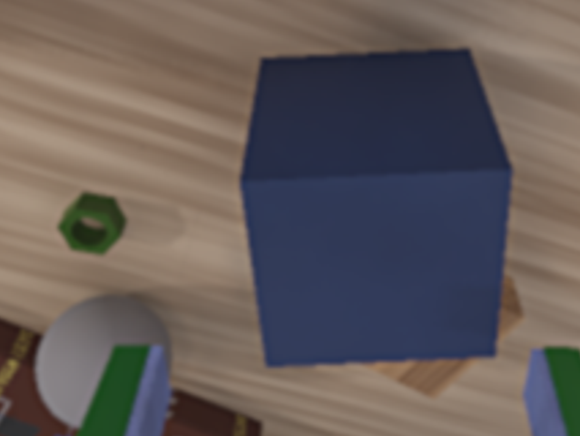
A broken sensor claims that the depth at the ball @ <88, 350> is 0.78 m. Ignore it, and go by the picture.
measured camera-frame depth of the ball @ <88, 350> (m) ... 0.227
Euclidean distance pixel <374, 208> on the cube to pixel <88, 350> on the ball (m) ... 0.108
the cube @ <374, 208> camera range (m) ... 0.158
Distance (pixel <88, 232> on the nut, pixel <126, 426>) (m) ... 0.113
